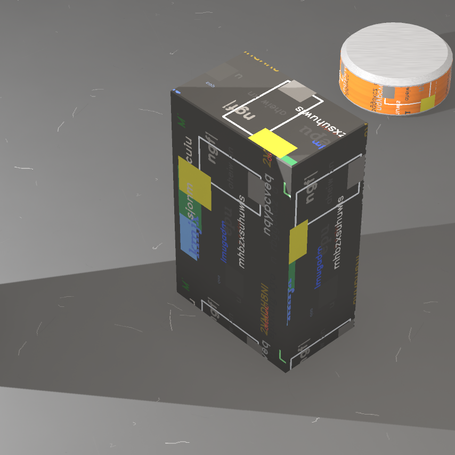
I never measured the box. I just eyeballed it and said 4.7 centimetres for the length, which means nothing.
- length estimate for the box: 18.1 centimetres
